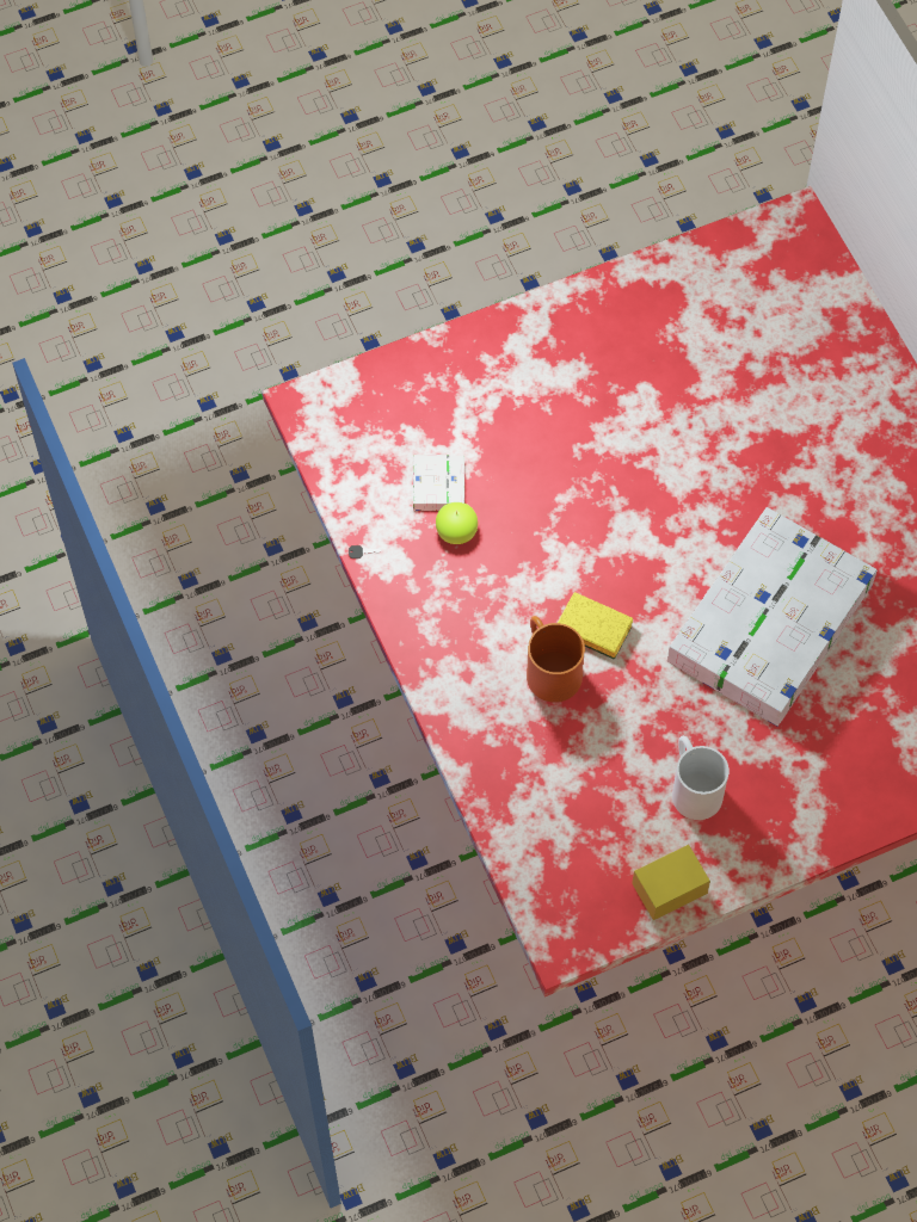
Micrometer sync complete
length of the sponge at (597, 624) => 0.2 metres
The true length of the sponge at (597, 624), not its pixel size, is 0.2 metres.
